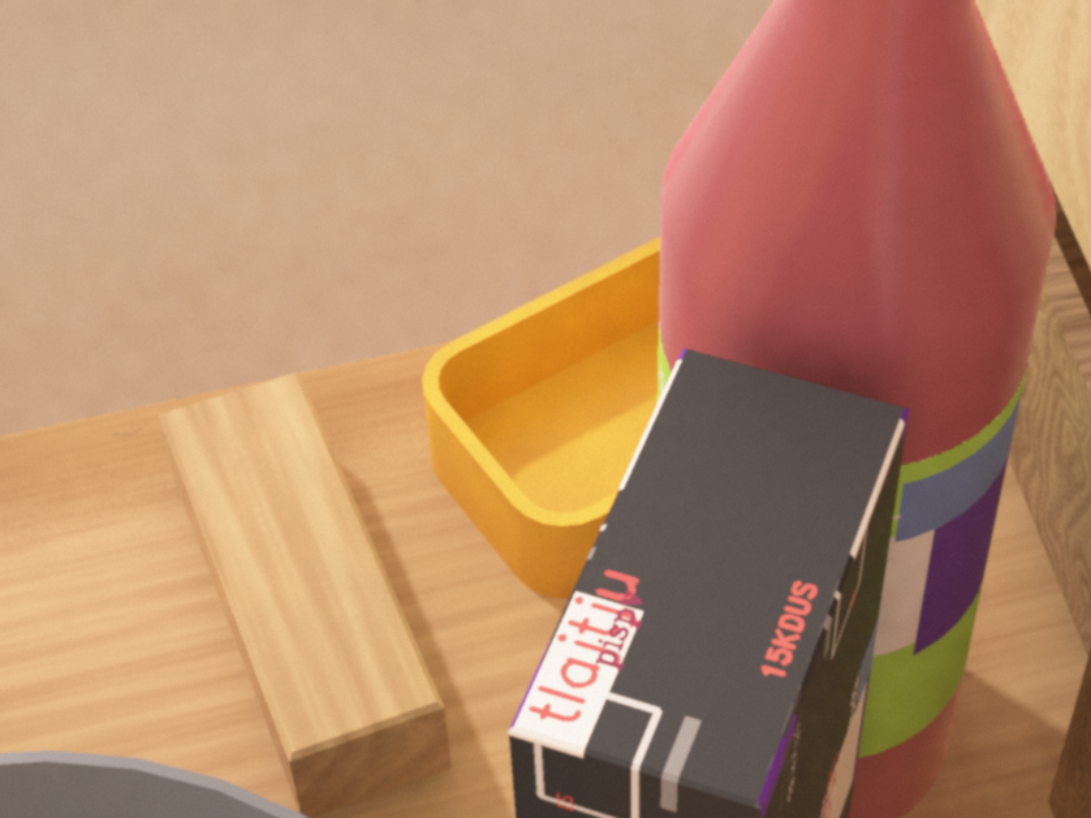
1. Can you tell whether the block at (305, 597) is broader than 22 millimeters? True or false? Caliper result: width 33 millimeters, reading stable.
True
